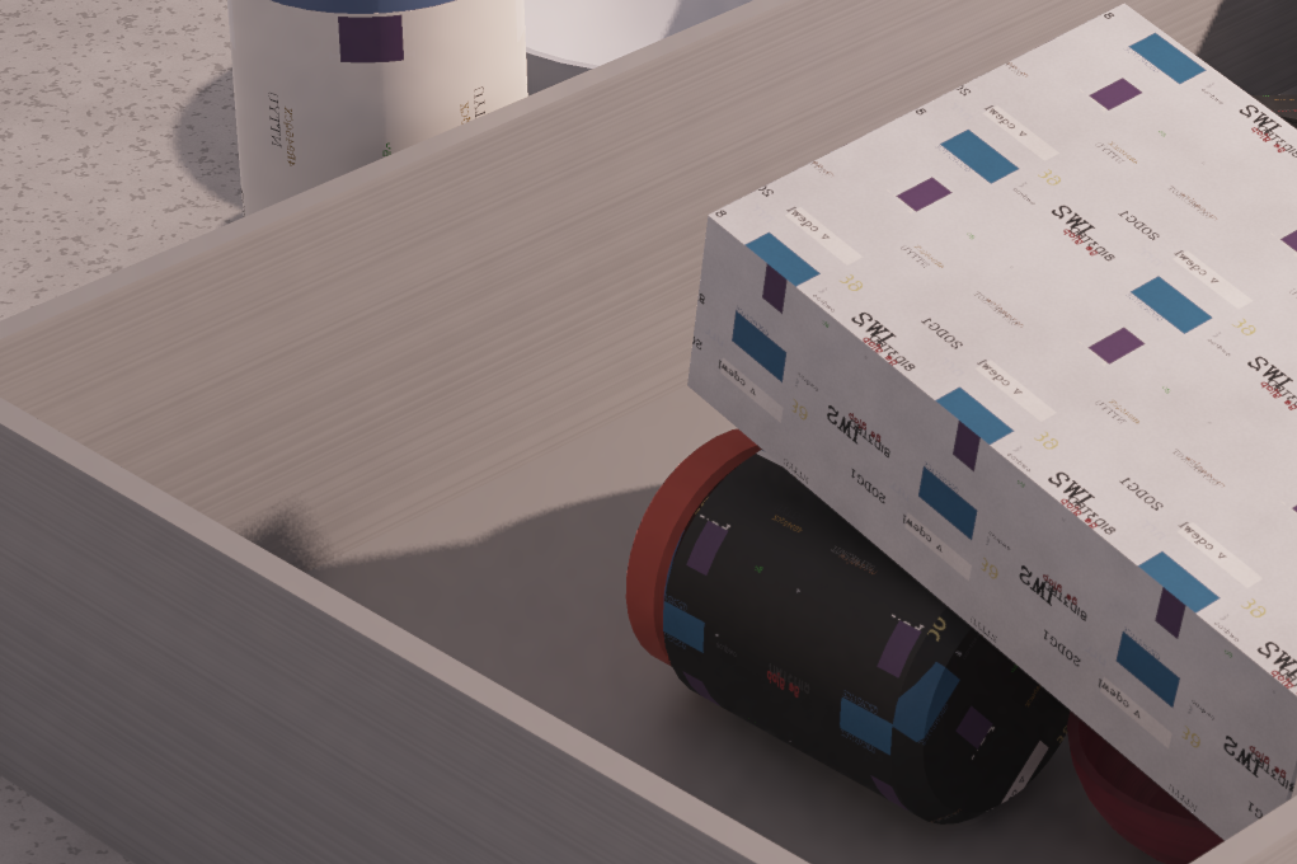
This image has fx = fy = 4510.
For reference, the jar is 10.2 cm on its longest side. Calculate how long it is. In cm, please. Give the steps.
Physical size = 10.2 cm (your figure)
There's nothing to calculate: the length is 10.2 cm.
